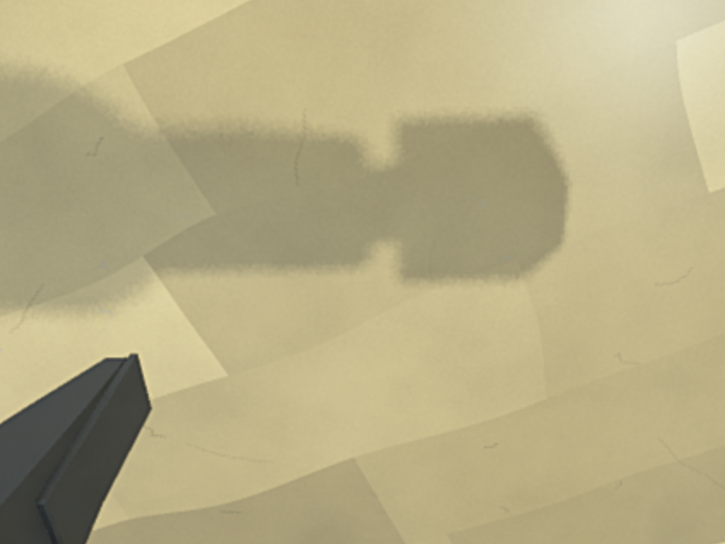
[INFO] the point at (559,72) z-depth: 13.5cm
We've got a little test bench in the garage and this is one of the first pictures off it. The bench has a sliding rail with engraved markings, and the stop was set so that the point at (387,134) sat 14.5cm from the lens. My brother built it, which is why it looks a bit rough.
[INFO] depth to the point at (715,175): 14.6cm
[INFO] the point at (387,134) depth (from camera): 14.5cm
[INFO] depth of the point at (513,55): 13.4cm
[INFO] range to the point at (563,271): 16.1cm
